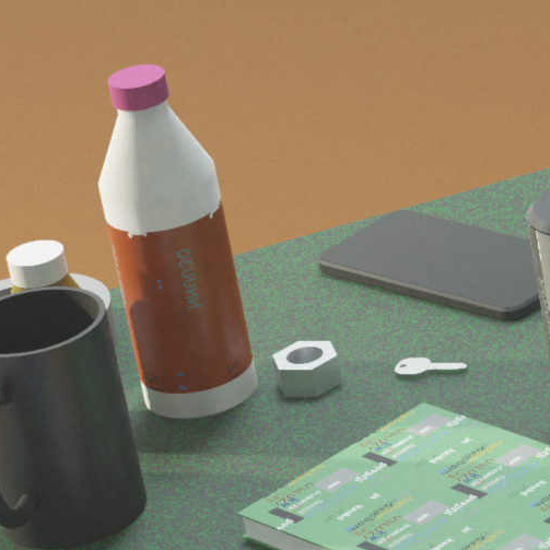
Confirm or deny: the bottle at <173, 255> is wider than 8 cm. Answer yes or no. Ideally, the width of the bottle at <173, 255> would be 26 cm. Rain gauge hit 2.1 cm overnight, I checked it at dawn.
No
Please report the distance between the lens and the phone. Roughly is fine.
221 cm
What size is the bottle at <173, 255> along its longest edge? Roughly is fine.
19 cm
